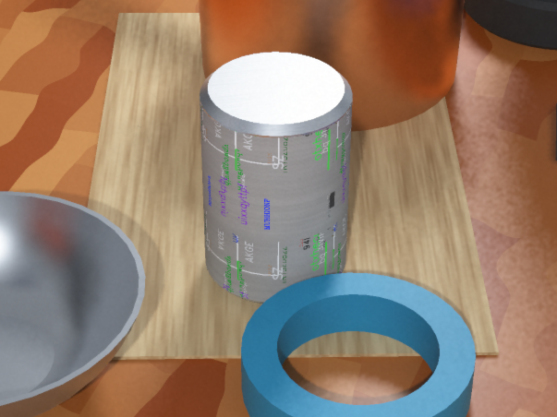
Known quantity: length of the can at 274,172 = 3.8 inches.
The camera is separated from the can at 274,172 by 20.7 inches.
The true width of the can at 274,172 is 2.3 inches.
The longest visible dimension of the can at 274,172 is 3.8 inches.
